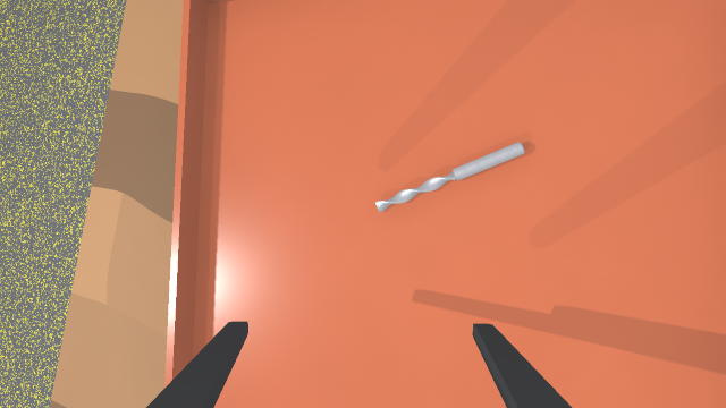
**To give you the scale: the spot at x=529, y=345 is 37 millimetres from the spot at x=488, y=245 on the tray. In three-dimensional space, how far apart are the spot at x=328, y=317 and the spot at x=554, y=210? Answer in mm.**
95

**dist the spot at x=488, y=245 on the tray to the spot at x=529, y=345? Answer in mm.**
37

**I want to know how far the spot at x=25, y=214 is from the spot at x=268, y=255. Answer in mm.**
1438

